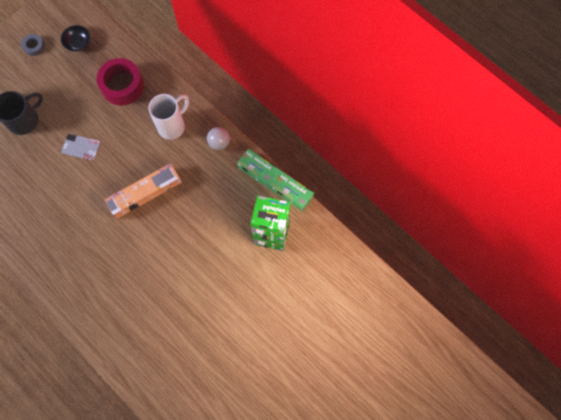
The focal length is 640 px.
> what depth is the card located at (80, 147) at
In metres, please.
1.62 meters
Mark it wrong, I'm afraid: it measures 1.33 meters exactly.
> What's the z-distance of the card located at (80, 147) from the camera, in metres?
1.33 meters
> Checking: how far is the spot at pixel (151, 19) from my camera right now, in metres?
2.02 meters
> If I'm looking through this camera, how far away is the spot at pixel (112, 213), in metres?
1.26 meters
